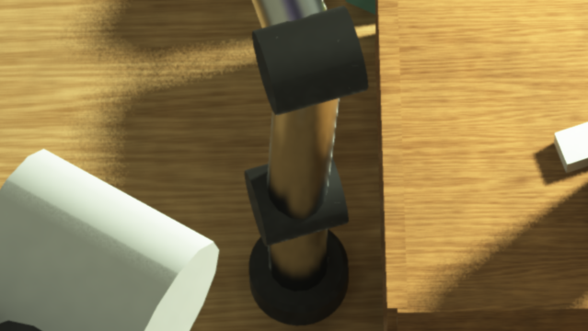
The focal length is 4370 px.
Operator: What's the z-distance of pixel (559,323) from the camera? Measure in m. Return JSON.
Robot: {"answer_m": 3.13}
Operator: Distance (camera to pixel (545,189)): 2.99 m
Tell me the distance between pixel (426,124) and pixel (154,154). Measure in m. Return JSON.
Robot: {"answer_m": 0.27}
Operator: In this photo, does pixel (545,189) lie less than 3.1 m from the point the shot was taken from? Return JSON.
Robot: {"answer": true}
